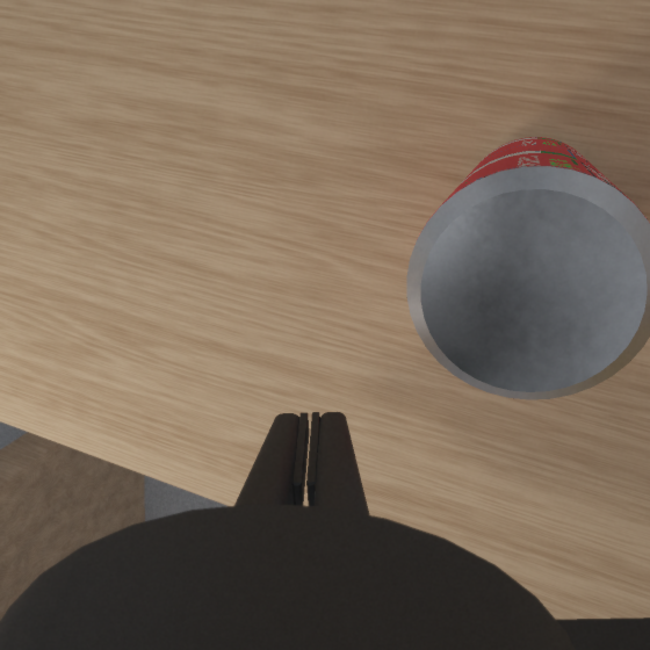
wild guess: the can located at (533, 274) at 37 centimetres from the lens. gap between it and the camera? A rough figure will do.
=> 11 centimetres
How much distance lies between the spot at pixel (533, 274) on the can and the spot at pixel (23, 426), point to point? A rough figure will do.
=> 39 centimetres
